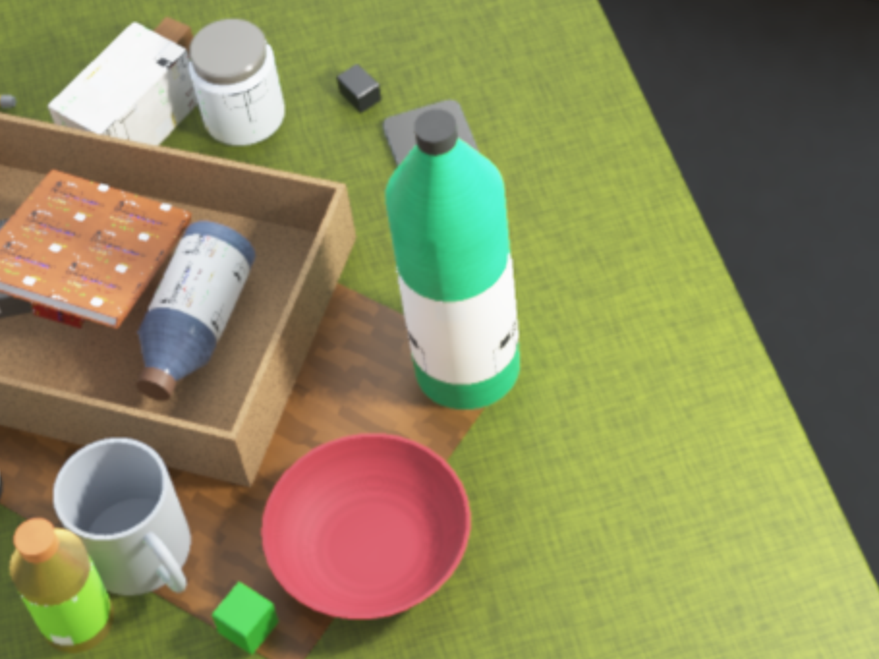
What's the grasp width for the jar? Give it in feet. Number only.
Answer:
0.2
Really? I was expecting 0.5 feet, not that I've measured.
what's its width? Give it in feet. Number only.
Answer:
0.2
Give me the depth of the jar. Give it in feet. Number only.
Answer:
5.8
